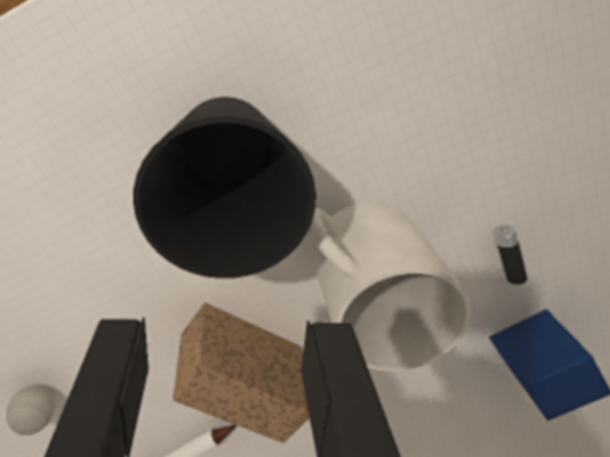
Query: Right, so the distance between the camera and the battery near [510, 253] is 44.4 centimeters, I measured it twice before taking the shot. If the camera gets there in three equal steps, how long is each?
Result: That would be 14.8 centimeters.
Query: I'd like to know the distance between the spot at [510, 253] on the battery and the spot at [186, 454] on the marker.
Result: 43.2 centimeters
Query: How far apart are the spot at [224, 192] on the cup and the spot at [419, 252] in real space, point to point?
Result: 16 centimeters
